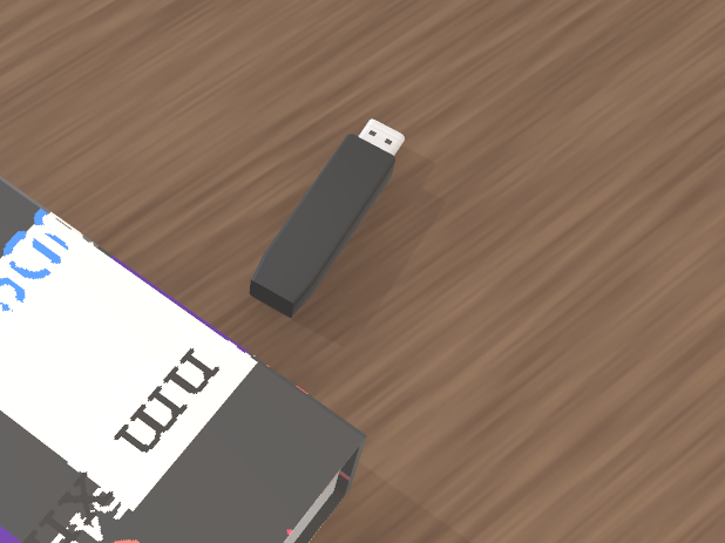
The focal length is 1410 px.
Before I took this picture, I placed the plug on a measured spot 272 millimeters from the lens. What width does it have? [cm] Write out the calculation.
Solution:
Distance from the camera ≈ 27.2 cm (your figure)
Opposite edges: (303, 199), (354, 233)
Size in the image = √((354 − 303)² + (233 − 199)²) = 61 px
Physical size = distance from the camera × size in the image ÷ focal length = 27.2 × 61 ÷ 1410 = 1.2 cm
